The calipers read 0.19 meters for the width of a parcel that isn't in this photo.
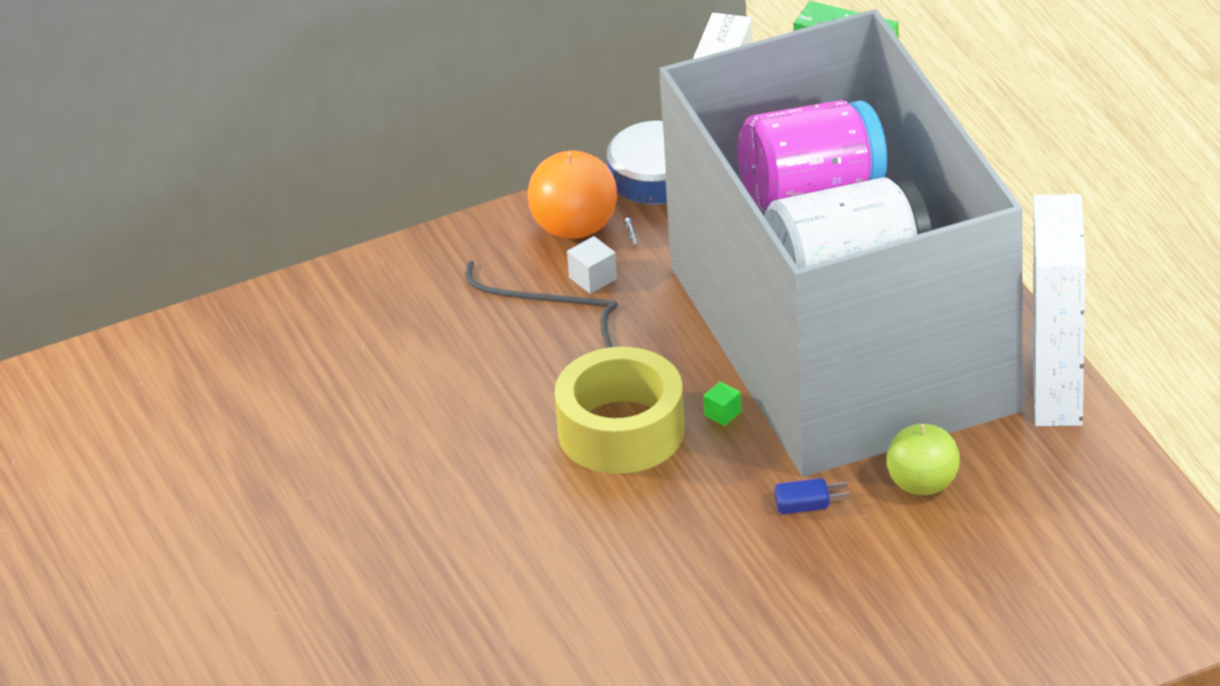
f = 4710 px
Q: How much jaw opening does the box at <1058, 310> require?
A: 0.04 meters.
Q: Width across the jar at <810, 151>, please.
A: 0.07 meters.
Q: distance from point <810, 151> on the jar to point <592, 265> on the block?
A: 0.25 meters.
